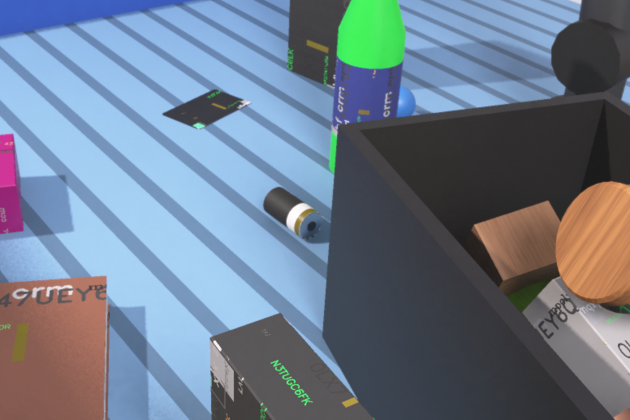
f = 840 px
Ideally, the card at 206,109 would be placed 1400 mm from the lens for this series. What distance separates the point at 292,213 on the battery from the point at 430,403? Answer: 286 mm
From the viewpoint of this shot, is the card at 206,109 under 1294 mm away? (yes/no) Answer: Yes
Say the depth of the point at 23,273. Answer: About 651 mm from the camera.
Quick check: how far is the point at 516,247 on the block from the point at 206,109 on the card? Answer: Roughly 511 mm.
